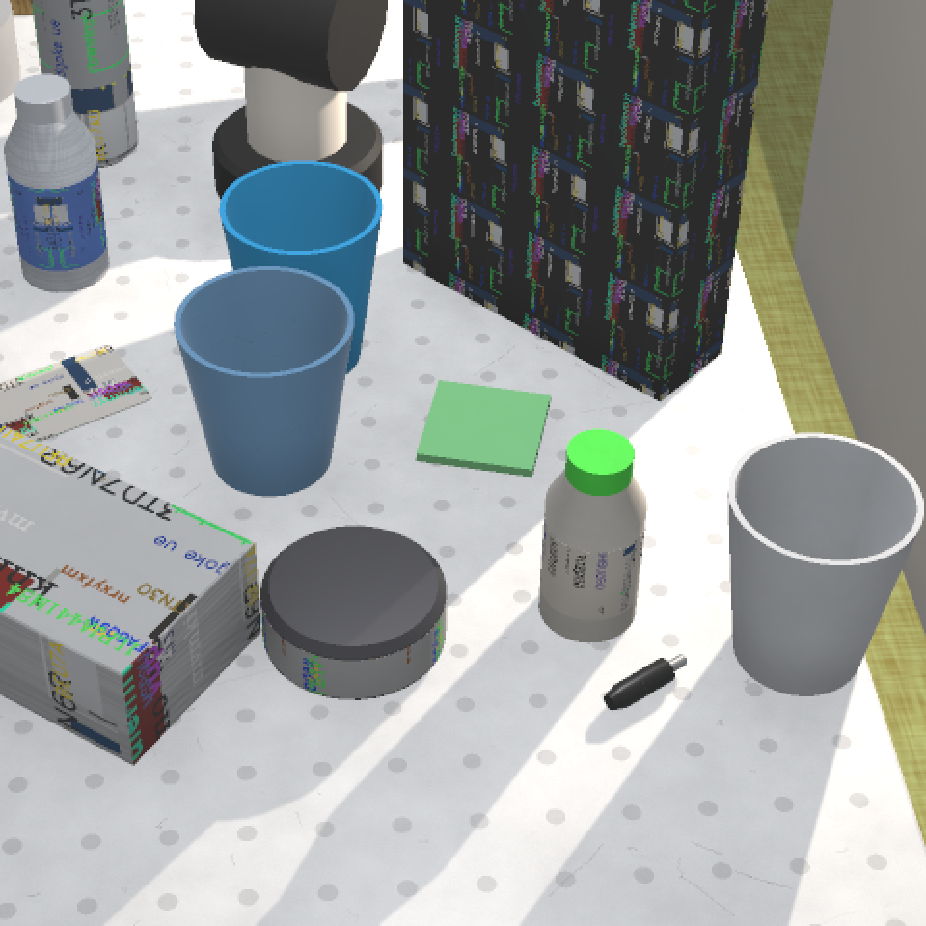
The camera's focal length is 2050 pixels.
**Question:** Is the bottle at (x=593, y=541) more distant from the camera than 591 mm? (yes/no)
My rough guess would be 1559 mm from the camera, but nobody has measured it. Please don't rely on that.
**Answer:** yes

